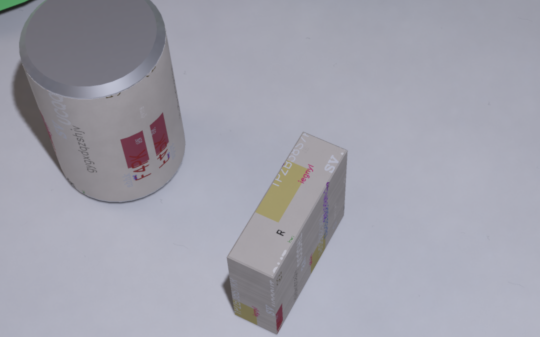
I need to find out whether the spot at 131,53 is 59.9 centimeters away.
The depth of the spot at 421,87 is 65.8 centimeters.
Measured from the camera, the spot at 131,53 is 53.9 centimeters away.
